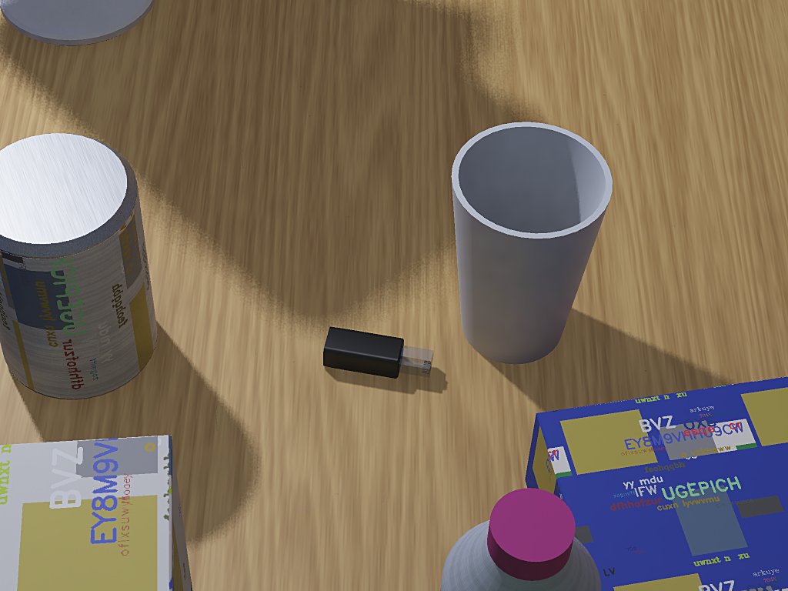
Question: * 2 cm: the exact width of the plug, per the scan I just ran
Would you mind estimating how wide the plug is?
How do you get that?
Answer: Physical size = 2.0 cm (given)
Answer: 2.0 cm
